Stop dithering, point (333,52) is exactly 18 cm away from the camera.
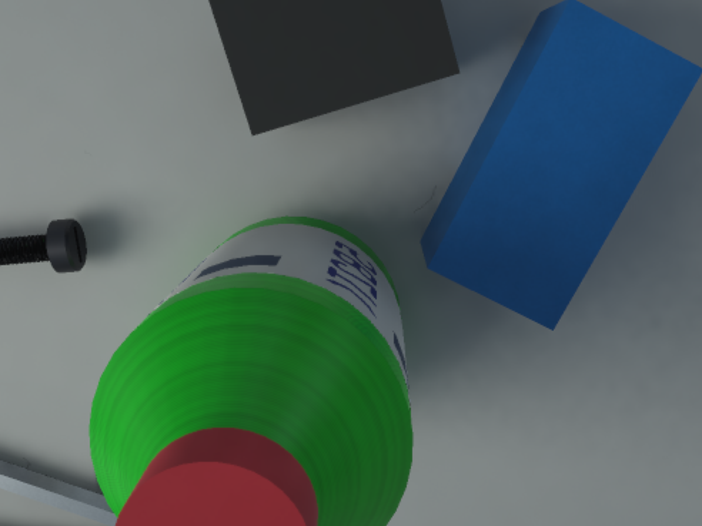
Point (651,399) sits 23.6 cm from the camera.
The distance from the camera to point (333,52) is 18 cm.
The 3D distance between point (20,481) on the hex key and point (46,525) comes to 1.9 cm.
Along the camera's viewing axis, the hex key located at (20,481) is 23.9 cm out.
